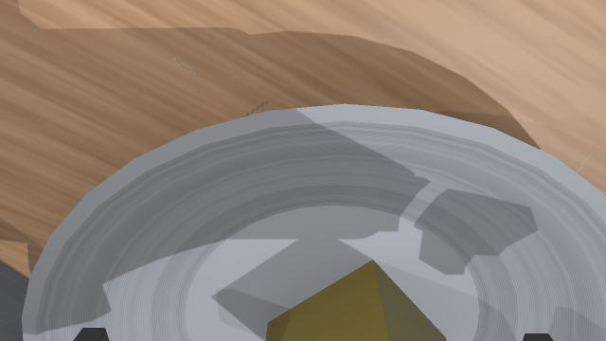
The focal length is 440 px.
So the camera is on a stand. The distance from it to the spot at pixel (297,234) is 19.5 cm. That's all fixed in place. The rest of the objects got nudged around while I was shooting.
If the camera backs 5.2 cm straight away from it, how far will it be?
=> 24.7 cm.
